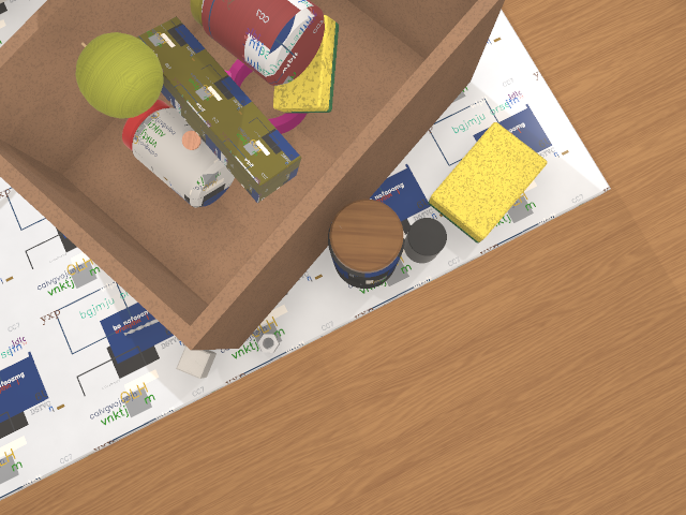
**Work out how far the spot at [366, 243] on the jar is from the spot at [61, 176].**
0.368 metres

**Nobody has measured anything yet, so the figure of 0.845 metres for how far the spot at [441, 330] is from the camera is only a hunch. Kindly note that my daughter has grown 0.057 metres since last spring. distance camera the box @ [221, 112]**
0.505 metres

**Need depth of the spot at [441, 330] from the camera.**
1.332 metres

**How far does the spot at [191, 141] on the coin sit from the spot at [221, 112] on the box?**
0.06 metres

